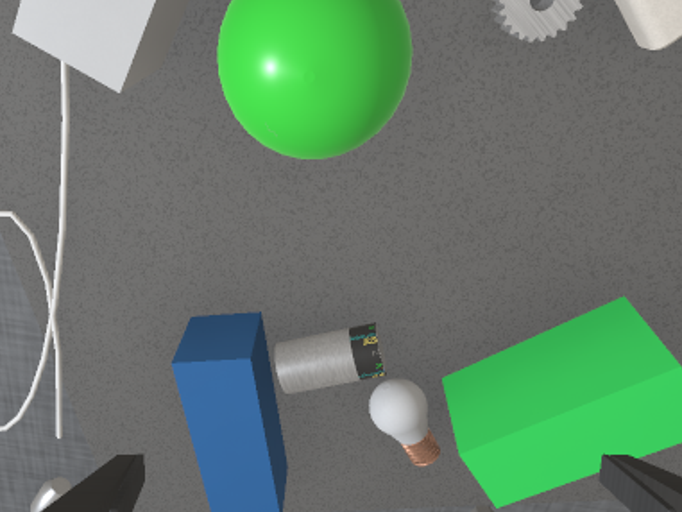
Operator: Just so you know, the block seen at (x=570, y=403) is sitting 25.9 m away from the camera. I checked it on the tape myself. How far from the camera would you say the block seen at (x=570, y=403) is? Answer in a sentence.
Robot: Roughly 25.9 cm. The 25.9 m figure must have the wrong number or unit.
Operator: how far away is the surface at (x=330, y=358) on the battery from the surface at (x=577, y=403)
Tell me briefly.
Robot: Roughly 10.6 cm in a straight line.
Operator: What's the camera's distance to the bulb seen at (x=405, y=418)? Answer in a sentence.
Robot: I'd estimate 29.4 cm.
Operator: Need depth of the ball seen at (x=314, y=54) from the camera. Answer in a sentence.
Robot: Its depth is about 18.8 cm.
